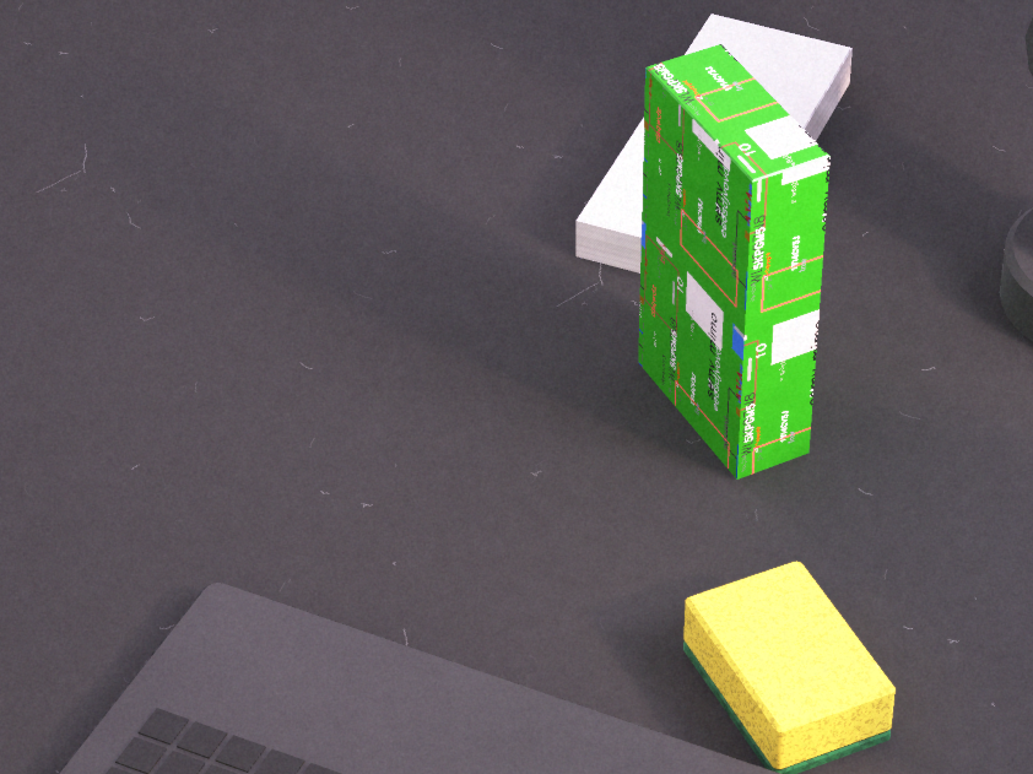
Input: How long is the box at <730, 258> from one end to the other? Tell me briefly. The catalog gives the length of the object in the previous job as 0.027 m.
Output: Approximately 0.2 m.
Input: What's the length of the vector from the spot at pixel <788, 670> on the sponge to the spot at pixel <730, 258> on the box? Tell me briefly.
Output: ~0.2 m
